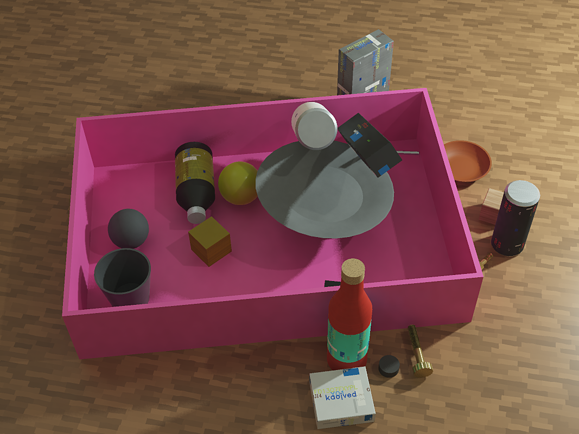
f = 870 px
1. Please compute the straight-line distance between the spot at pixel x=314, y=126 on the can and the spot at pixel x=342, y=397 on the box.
Roughly 16.4 inches.
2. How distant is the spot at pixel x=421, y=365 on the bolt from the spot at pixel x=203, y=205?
Roughly 17.5 inches.
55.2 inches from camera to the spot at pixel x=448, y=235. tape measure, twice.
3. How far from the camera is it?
55.2 inches.
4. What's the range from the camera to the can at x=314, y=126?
Roughly 53.2 inches.
